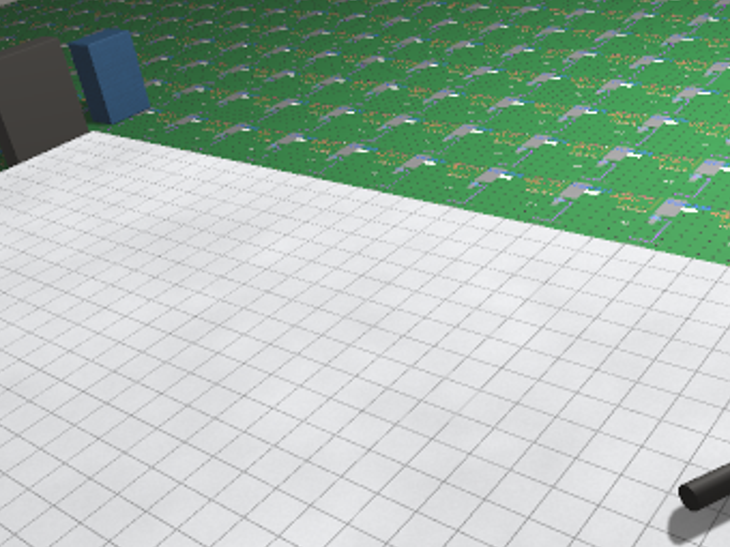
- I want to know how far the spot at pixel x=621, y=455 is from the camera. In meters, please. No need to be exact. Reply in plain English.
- The distance from the camera to the spot at pixel x=621, y=455 is 0.19 metres.
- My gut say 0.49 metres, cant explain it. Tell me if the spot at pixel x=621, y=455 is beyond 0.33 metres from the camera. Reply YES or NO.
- NO.
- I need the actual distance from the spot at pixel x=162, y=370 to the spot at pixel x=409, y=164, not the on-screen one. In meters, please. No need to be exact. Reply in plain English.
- In the real scene, the spot at pixel x=162, y=370 and the spot at pixel x=409, y=164 are separated by 1.94 metres, point to point.
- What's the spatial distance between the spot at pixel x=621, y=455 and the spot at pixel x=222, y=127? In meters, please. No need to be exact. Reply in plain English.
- The straight-line distance between the spot at pixel x=621, y=455 and the spot at pixel x=222, y=127 is 2.46 metres.
